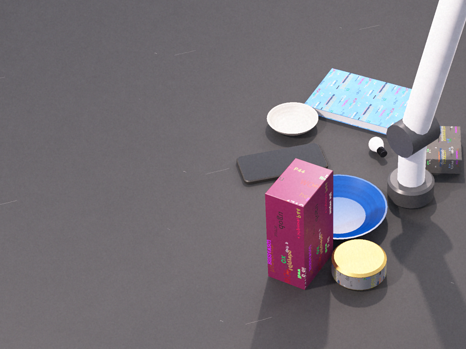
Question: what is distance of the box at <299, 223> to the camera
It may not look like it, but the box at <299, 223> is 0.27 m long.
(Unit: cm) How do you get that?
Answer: True size ~ 27.0 cm (your figure)
Opposite edges: (299, 159), (299, 287)
Size in pixels = 287 - 159 = 128 px
Focal length ~ 1390 px
Depth = focal length * true size / size in pixels = 1390 * 27.0 / 128 = 293.2 cm
